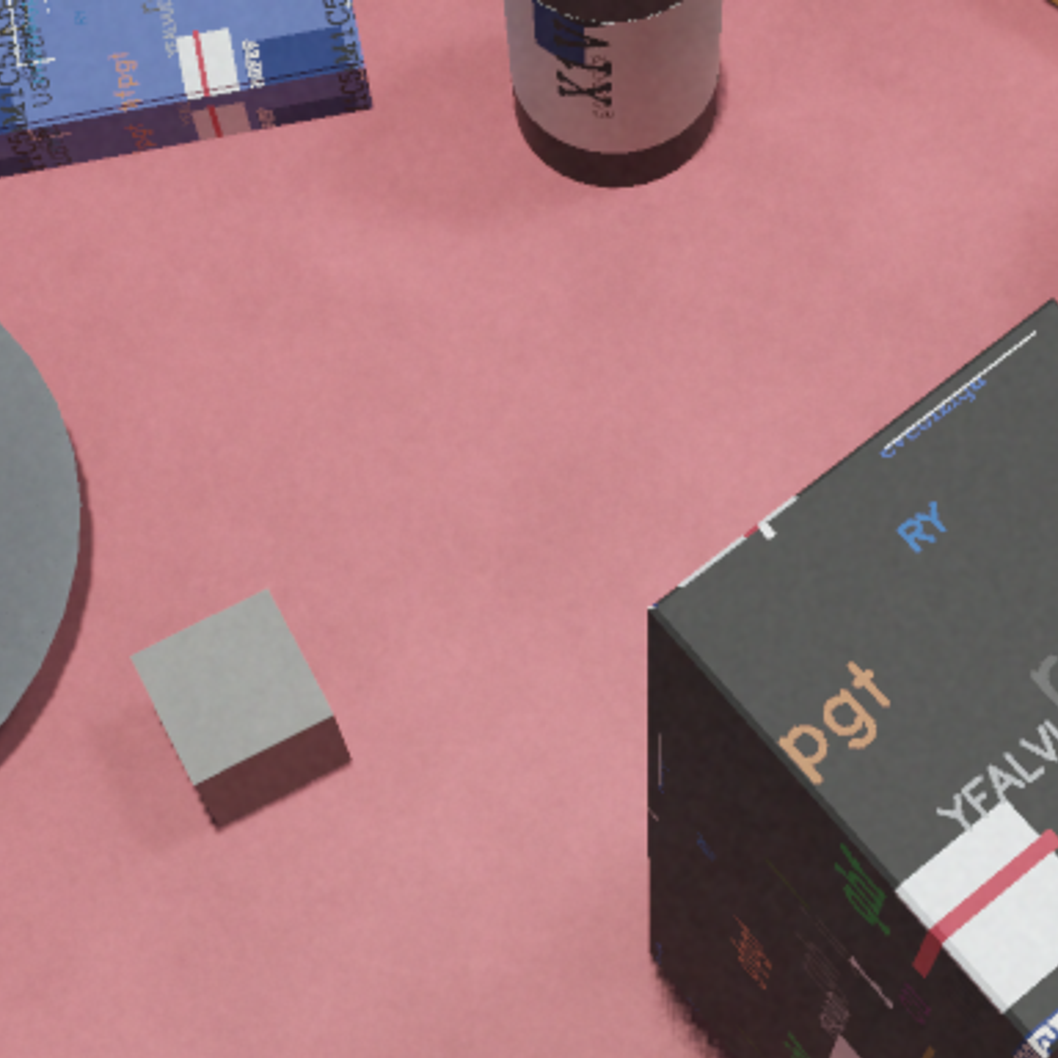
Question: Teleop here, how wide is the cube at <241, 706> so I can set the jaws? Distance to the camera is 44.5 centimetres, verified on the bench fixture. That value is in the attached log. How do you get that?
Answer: Depth ~ 44.5 cm (given)
Edges: (173, 742), (309, 674)
Apparent span = sqrt((309 - 173)**2 + (742 - 674)**2) = 152 px
Focal length ~ 2390 px
Physical span = depth * apparent span / focal length = 44.5 * 152 / 2390 = 2.8 cm
